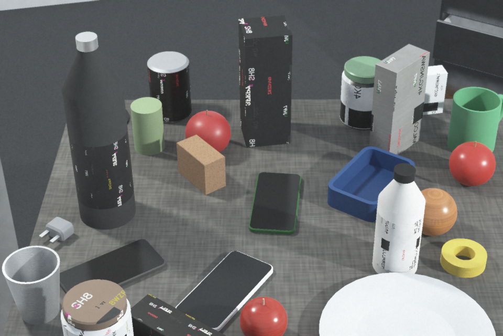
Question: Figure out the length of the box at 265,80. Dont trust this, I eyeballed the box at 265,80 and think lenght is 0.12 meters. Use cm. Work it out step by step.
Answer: Depth ≈ 160.1 cm
Endpoints: (265, 16), (267, 145)
Size in the image = √((267 − 265)² + (145 − 16)²) = 129 px
Focal length ≈ 940 px
Physical size = depth × size in the image / focal length = 160.1 × 129 / 940 = 22.0 cm
